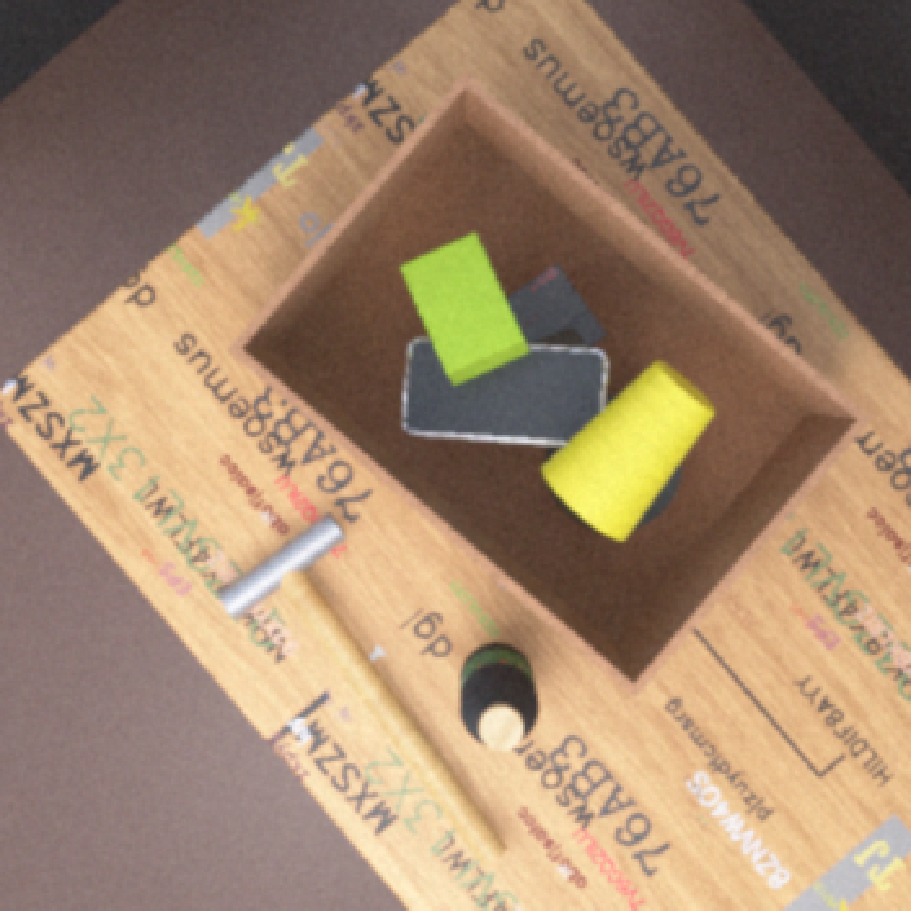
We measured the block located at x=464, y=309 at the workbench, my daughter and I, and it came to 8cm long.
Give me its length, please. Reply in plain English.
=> The span of the block located at x=464, y=309 along its longest direction is 8cm.
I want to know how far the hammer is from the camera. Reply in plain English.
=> The distance from the camera to the hammer is 139cm.
